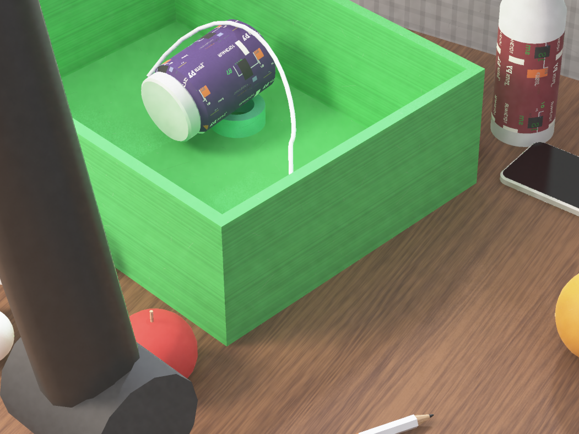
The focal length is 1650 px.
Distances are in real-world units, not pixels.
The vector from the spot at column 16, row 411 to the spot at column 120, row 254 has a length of 29.2 centimeters.
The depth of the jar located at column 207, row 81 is 144.4 centimeters.
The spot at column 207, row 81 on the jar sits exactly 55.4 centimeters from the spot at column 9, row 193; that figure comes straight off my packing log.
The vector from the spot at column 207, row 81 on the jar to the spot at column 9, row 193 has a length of 55.4 centimeters.
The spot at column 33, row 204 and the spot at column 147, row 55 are 72.2 centimeters apart.
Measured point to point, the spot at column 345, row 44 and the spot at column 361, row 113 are 6.8 centimeters apart.
